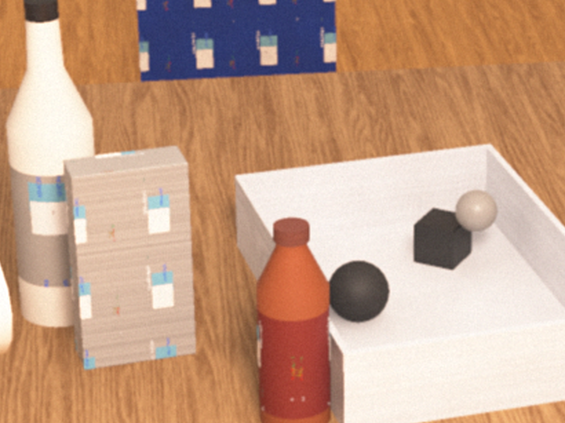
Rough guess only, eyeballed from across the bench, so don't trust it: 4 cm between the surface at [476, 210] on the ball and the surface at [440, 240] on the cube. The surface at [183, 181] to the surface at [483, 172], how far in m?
About 0.41 m, straight-line.
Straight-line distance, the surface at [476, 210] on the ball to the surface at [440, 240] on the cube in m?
About 0.05 m apart.
